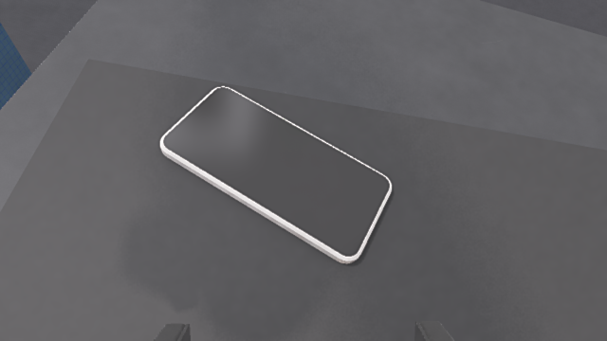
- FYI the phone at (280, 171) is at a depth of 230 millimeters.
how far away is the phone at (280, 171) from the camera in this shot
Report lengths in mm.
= 230
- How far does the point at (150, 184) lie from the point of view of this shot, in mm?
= 218
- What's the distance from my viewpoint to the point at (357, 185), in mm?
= 235
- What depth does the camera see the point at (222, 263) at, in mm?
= 201
